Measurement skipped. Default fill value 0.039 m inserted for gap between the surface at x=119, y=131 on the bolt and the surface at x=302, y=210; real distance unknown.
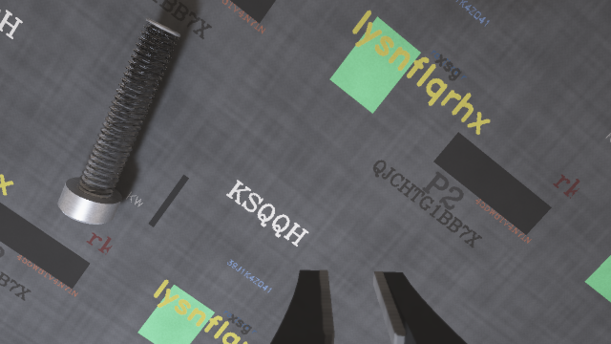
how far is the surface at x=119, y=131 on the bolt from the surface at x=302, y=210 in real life As the crow flies, the surface at x=119, y=131 on the bolt to the surface at x=302, y=210 is 0.092 m.
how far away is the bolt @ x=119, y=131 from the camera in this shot In camera coordinates, the bolt @ x=119, y=131 has a depth of 0.179 m.
